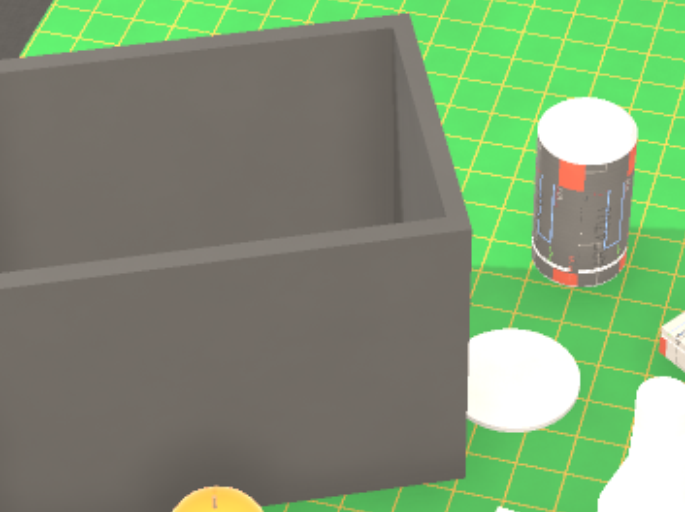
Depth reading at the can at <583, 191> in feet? 5.2
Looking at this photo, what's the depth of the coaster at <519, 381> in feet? 5.2
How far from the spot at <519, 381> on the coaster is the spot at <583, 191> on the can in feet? 0.4
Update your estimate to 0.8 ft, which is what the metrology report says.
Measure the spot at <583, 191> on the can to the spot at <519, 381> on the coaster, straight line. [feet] 0.8
